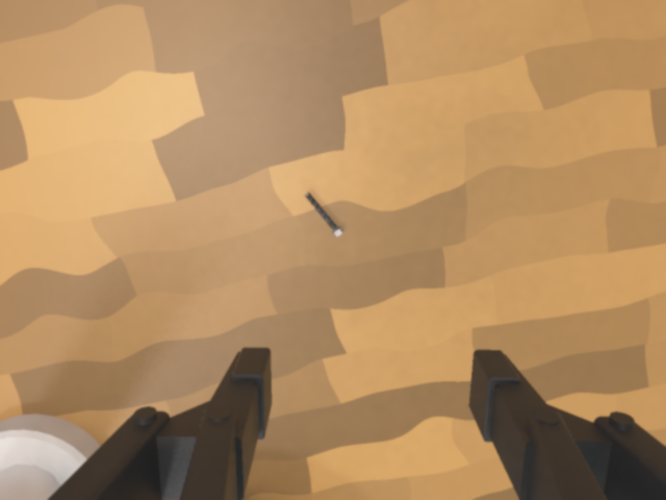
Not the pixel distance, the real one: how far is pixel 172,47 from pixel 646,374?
roughly 351 mm
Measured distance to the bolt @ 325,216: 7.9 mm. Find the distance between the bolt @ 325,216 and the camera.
It looks closer to 313 mm, so I'd double-check that 7.9 mm.
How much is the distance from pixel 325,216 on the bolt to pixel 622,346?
roughly 209 mm
